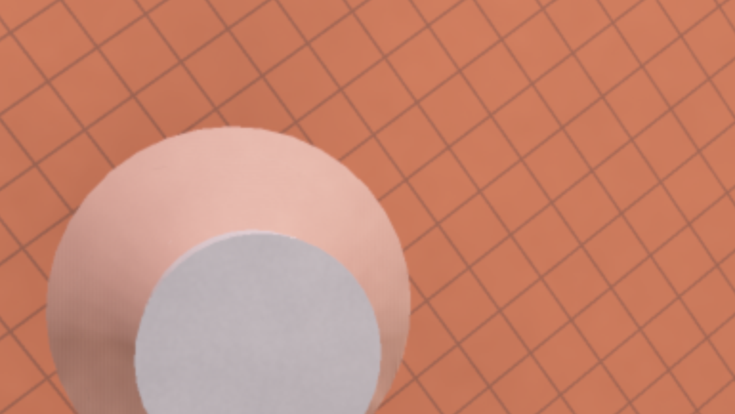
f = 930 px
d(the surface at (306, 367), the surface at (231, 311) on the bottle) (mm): 11
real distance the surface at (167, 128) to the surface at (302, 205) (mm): 141
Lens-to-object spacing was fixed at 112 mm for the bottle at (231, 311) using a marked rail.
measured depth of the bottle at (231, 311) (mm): 112
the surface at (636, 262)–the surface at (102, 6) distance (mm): 186
